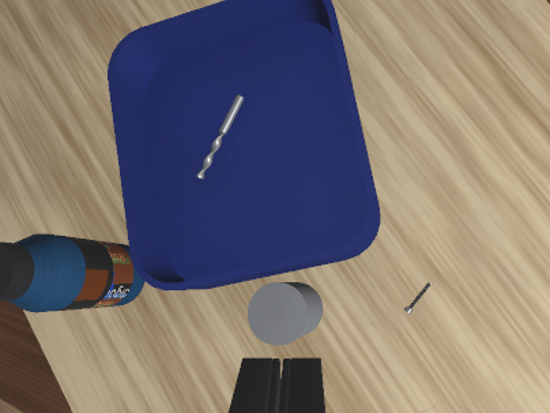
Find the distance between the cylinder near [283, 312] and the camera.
24.1 cm.

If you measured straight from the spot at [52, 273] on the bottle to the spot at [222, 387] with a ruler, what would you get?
12.7 cm.

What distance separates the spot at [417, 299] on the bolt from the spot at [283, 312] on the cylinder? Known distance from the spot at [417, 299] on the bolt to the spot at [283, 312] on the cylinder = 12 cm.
12 cm.

